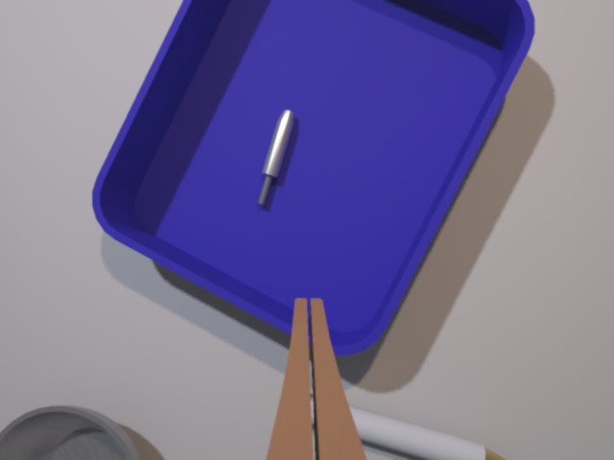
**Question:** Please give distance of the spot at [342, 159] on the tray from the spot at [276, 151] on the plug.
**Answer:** About 0.038 metres, straight-line.

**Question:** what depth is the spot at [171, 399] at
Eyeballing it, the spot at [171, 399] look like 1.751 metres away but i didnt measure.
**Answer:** It's roughly 0.295 metres from the lens.

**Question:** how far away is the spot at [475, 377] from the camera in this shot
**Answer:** About 0.273 metres from the camera.

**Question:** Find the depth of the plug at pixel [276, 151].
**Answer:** The depth is 0.278 metres.

